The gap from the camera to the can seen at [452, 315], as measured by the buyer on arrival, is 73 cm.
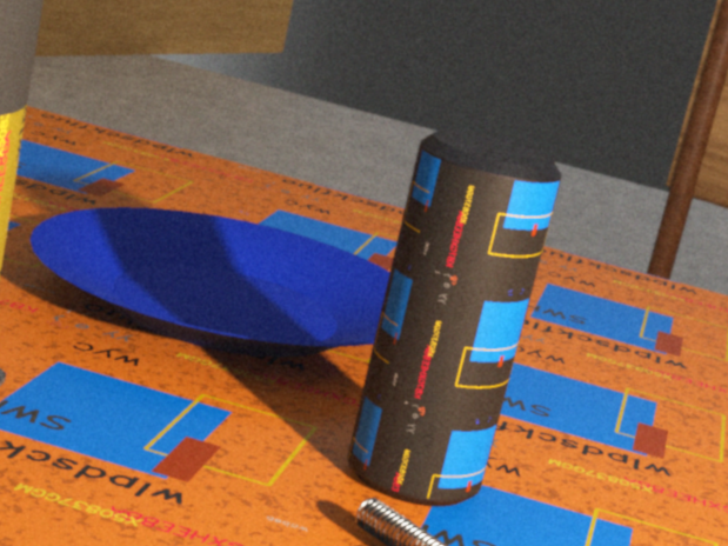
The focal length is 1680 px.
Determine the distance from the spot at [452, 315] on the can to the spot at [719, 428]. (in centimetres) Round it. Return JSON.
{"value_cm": 29}

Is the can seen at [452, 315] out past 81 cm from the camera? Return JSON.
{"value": false}

